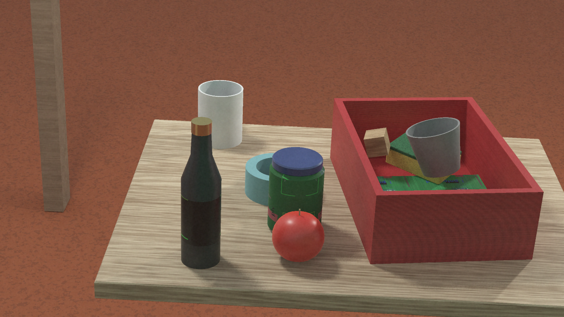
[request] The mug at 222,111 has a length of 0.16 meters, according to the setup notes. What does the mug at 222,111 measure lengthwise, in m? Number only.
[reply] 0.16
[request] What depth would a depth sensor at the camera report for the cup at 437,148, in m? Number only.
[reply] 1.93
